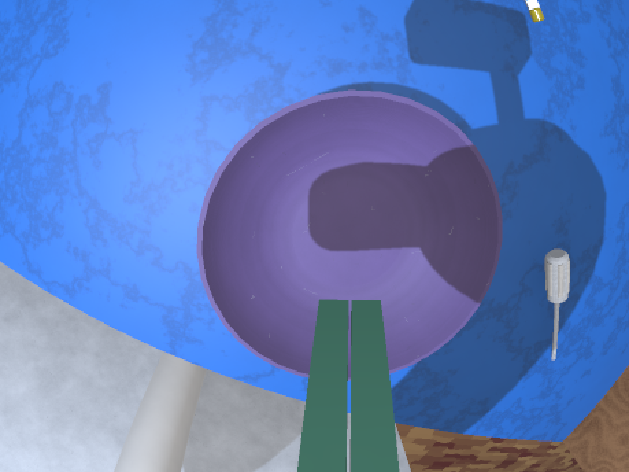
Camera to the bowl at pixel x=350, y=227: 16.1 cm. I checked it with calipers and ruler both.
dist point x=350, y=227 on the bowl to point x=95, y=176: 13.4 cm
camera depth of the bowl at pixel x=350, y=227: 16.1 cm
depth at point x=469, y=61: 13.8 cm
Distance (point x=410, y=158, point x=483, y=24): 8.4 cm
